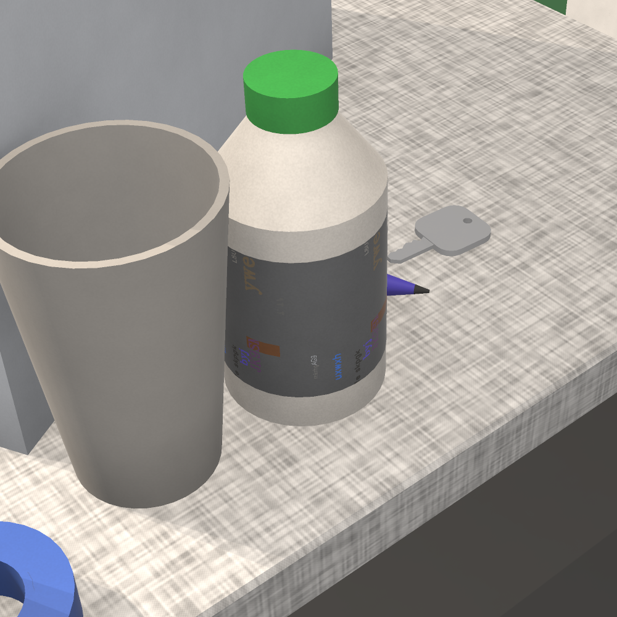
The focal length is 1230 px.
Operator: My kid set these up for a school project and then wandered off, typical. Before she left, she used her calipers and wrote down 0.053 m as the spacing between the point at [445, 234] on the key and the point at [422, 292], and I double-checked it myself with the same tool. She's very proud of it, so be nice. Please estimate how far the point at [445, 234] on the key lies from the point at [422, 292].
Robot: 0.053 m.
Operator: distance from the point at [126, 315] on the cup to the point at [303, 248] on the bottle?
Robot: 0.082 m.
